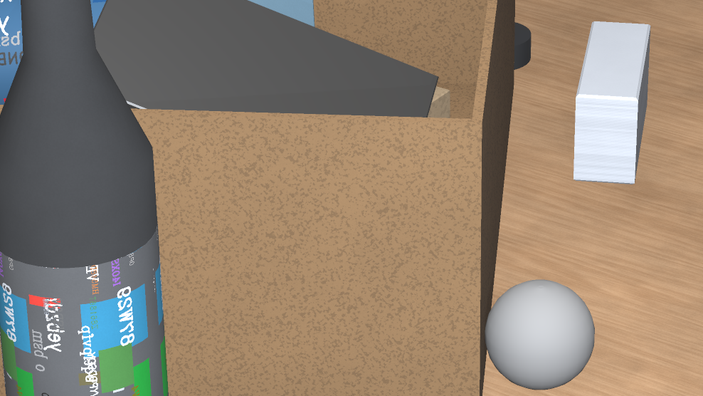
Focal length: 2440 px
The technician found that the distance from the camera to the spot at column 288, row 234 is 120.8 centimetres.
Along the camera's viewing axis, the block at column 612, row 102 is 145.4 centimetres out.
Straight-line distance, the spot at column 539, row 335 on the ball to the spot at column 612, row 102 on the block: 25.4 centimetres.
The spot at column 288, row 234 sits 120.8 centimetres from the camera.
